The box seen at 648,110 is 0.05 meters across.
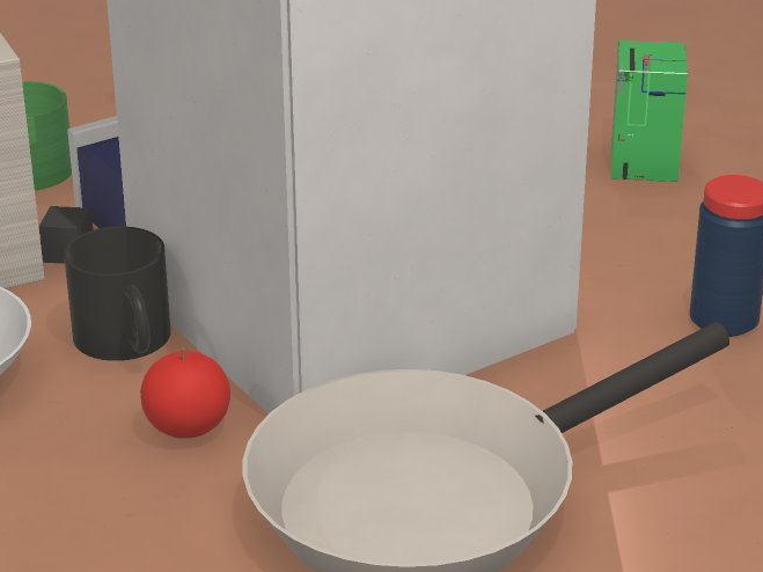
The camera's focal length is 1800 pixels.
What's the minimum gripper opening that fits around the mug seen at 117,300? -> 0.06 meters
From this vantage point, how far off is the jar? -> That's 1.11 meters.
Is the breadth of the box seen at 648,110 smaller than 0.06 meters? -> yes
